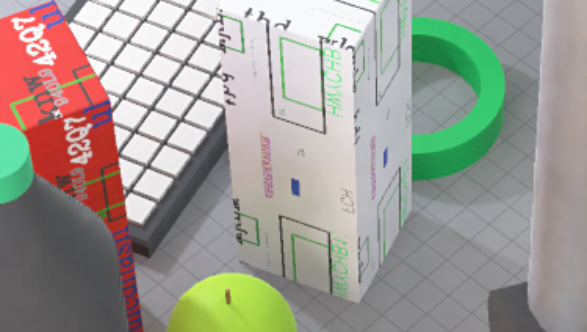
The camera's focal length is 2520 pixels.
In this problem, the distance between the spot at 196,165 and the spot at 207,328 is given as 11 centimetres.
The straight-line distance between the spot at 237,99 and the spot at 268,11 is 5 centimetres.
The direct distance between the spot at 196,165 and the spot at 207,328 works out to 11 centimetres.
